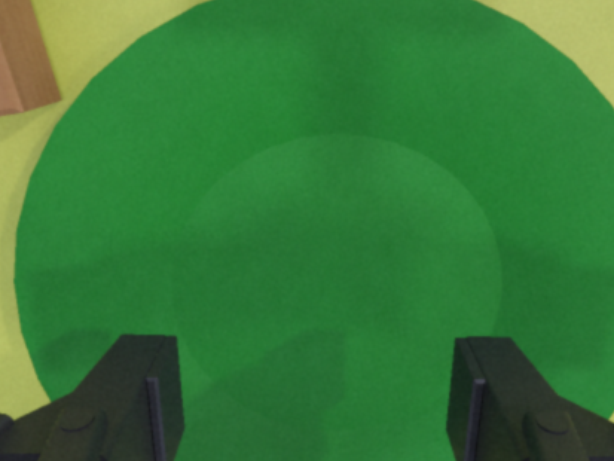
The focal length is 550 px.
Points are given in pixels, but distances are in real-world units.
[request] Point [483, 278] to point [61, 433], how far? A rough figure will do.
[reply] 0.1 m.
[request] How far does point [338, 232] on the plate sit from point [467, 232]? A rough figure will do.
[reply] 0.03 m.
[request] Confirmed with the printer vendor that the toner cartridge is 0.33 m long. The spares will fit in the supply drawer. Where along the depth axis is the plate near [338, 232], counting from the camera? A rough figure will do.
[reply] 0.14 m.
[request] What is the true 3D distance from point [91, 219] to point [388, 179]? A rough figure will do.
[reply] 0.07 m.
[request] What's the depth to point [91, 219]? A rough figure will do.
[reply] 0.13 m.
